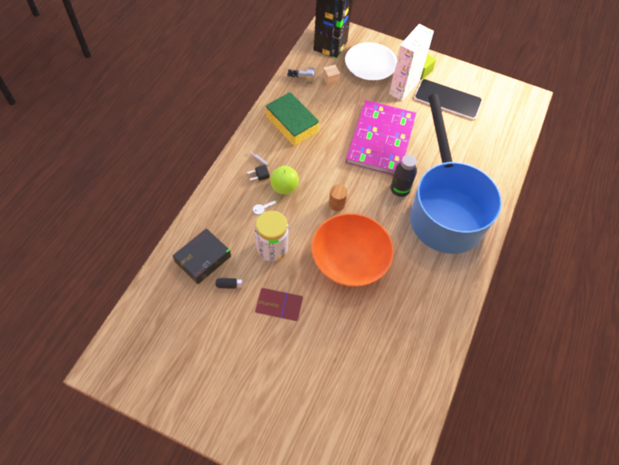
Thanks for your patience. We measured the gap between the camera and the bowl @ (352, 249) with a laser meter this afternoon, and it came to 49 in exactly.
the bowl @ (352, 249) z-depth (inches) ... 49
